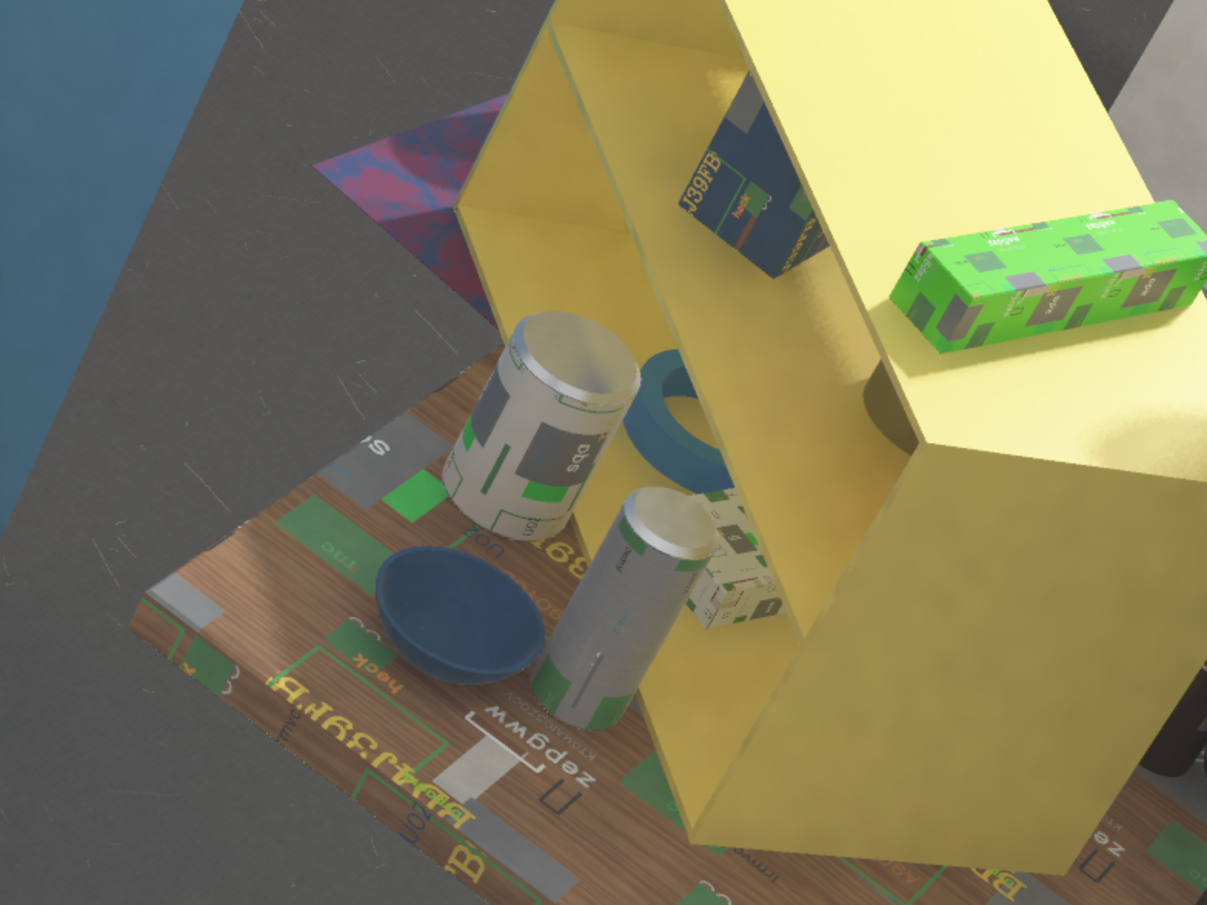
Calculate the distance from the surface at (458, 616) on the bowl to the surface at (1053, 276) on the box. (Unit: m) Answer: 0.37 m
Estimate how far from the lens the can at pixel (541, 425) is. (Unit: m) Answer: 2.47 m
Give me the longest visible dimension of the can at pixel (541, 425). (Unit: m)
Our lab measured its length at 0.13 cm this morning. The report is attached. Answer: That 0.13 cm doesn't fit this picture. I'd estimate 0.13 m.
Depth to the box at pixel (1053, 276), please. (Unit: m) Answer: 2.34 m
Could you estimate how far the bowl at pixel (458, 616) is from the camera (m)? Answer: 2.44 m
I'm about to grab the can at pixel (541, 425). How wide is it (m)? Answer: 0.07 m
